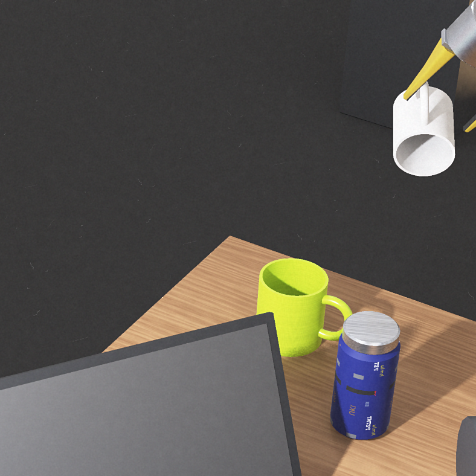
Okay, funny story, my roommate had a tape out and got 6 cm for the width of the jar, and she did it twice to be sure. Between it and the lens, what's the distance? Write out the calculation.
True size ≈ 6.0 cm (from the question)
Endpoints: (335, 371), (395, 379)
Size in the image = sqrt((395 - 335)^2 + (379 - 371)^2) = 61 px
Focal length ≈ 1460 px
Depth = focal length * true size / size in the image = 1460 * 6.0 / 61 = 143.6 cm
